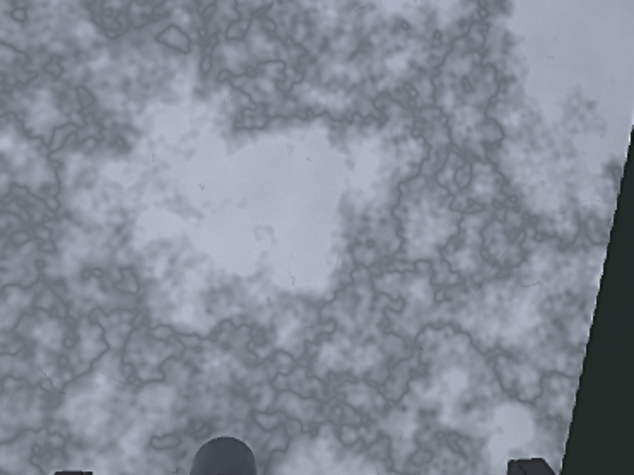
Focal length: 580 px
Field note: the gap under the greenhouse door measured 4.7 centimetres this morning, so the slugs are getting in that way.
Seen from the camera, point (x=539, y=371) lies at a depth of 31 centimetres.
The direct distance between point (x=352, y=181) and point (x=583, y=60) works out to 14.8 centimetres.
